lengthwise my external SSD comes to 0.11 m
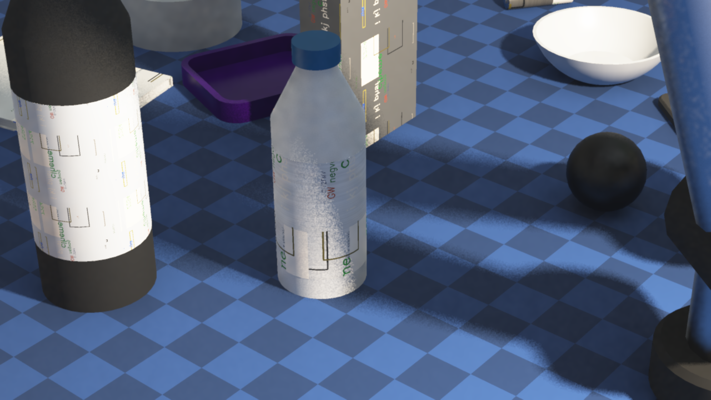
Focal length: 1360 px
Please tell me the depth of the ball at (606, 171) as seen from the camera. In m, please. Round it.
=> 0.94 m
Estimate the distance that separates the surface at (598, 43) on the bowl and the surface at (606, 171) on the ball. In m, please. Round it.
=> 0.29 m
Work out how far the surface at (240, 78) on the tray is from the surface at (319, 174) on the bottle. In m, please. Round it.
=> 0.34 m
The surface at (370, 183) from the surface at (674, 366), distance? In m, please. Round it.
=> 0.31 m
